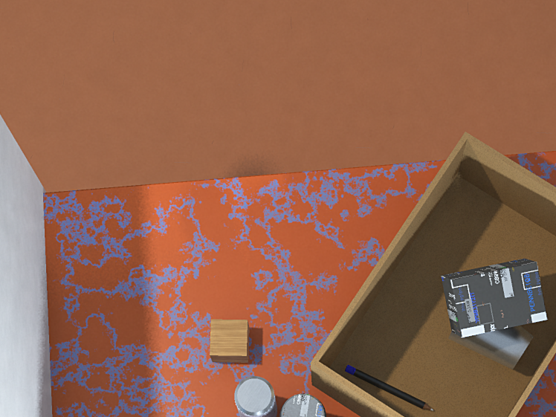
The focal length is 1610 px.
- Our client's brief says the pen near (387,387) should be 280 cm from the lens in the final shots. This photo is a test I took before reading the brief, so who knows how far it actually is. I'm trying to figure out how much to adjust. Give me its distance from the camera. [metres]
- 2.25 m
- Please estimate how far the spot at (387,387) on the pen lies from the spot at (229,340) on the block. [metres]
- 0.23 m
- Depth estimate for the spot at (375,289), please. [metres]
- 2.22 m
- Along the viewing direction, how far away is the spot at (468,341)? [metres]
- 2.21 m
